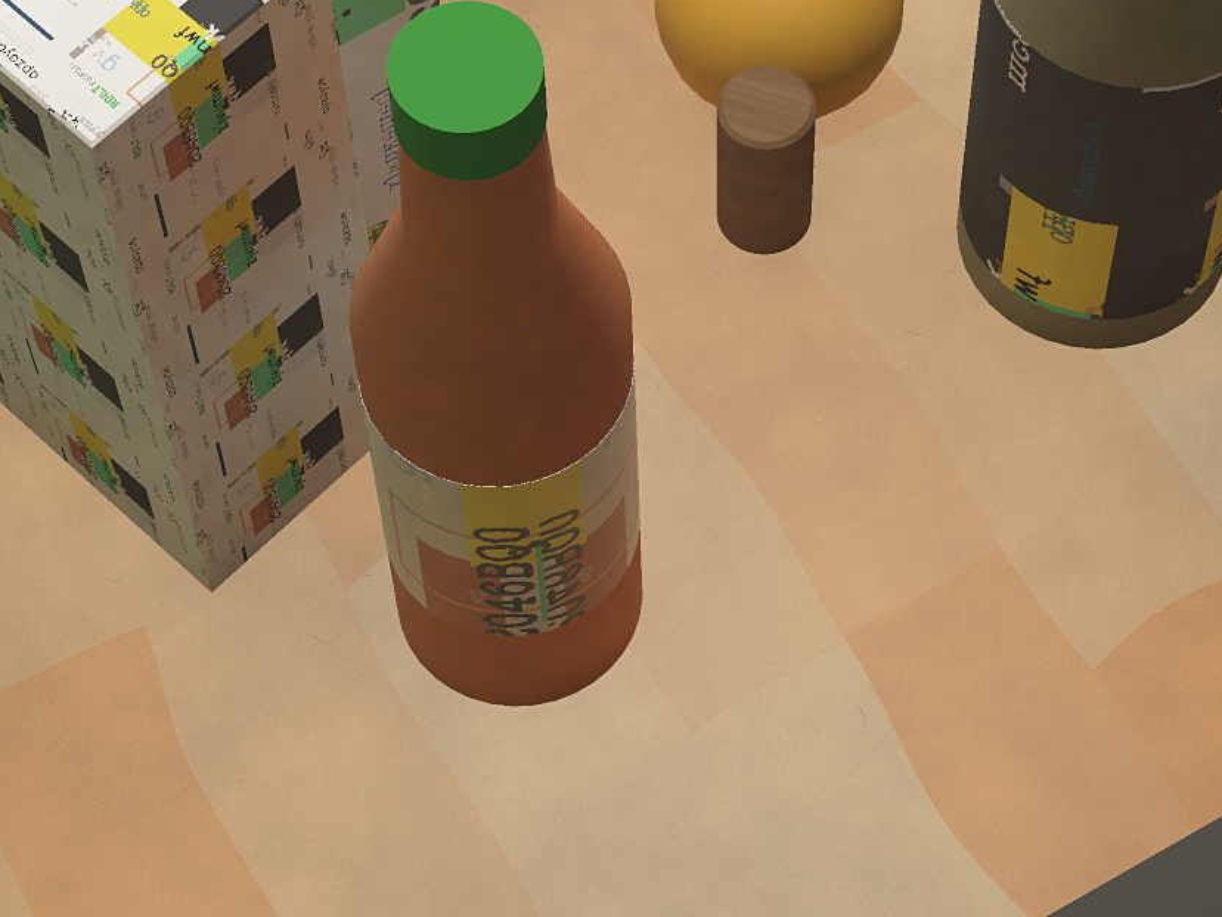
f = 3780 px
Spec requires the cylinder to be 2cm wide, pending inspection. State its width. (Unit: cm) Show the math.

Distance: about 93.3 cm
Edge pixels: (717, 160), (812, 160)
Span in pixels = 812 - 717 = 95 px
Physical span = distance * span in pixels / focal length = 93.3 * 95 / 3780 = 2.3 cm
